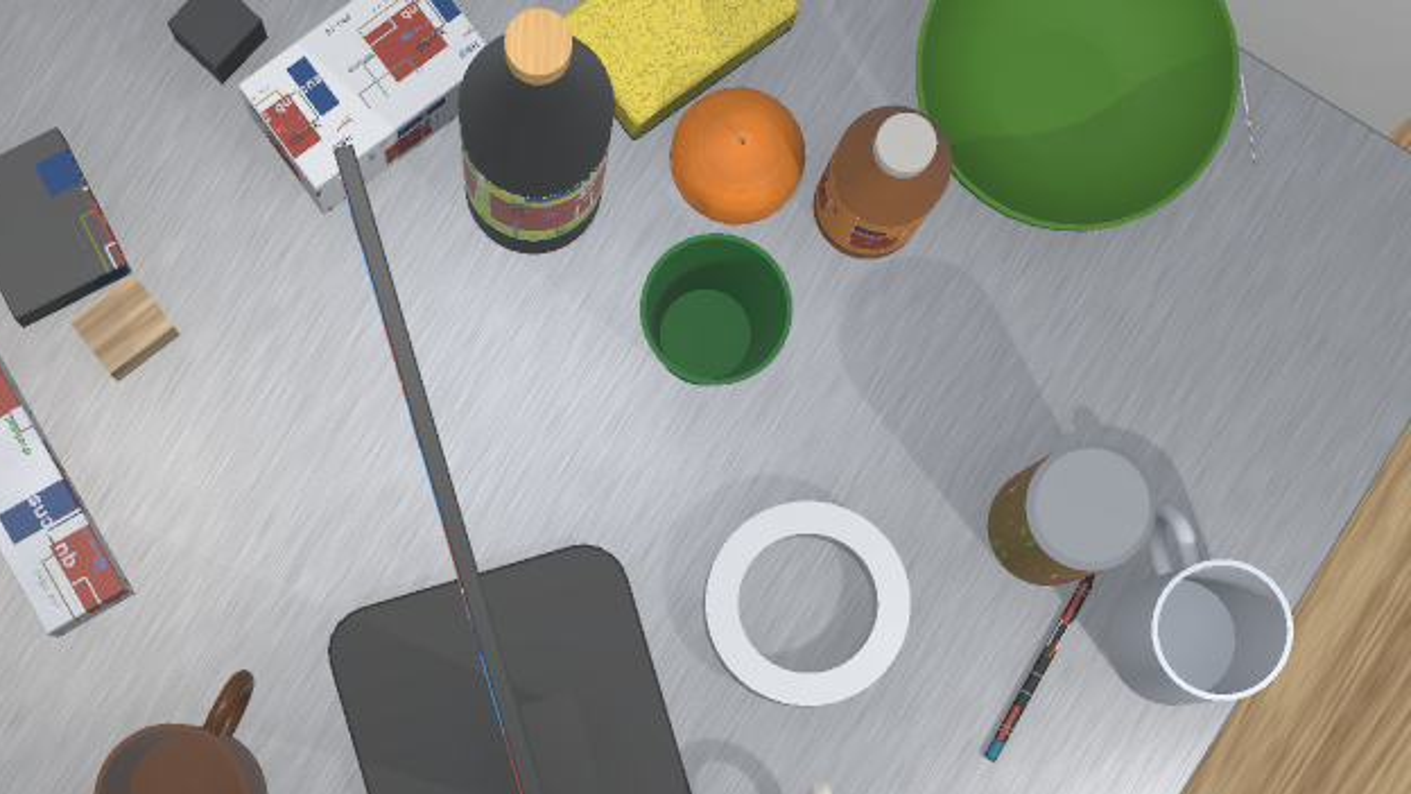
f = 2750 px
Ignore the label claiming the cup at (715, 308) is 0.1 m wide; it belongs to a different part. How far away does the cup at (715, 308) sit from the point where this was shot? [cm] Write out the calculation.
Actual size ~ 8.1 cm
Edges: (641, 309), (792, 309)
Size in pixels = 792 - 641 = 151 px
Depth = focal length * actual size / size in pixels = 2750 * 8.1 / 151 = 147.5 cm
